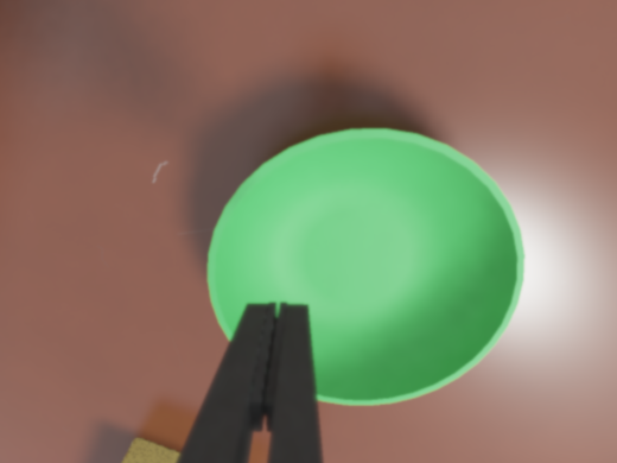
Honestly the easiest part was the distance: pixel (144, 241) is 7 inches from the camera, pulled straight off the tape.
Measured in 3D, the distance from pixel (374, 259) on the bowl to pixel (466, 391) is 4 inches.
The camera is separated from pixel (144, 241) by 7 inches.
